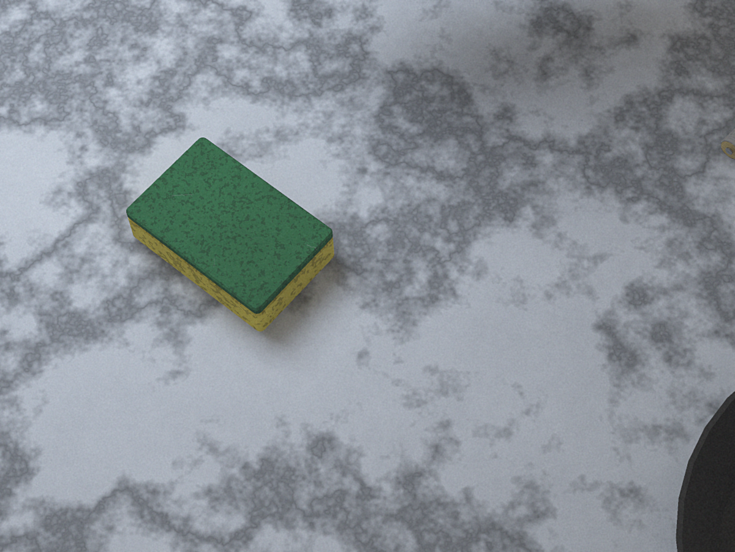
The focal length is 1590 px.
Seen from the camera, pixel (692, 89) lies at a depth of 96 centimetres.
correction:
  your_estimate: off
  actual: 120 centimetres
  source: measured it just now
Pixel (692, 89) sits 120 centimetres from the camera.
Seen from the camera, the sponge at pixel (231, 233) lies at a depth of 111 centimetres.
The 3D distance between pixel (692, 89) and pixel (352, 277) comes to 30 centimetres.
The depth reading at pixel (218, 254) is 110 centimetres.
